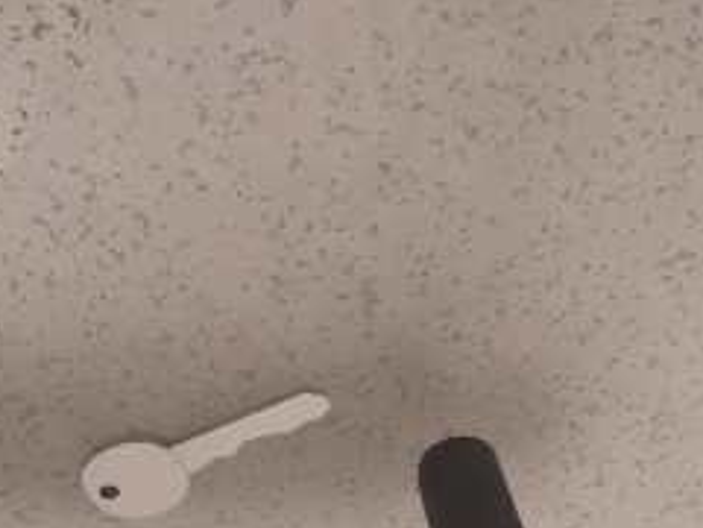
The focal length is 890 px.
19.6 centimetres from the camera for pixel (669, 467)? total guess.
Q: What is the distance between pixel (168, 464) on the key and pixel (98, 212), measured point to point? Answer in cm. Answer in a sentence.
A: The distance is about 5.5 centimetres.
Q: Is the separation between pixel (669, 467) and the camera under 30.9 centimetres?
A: yes
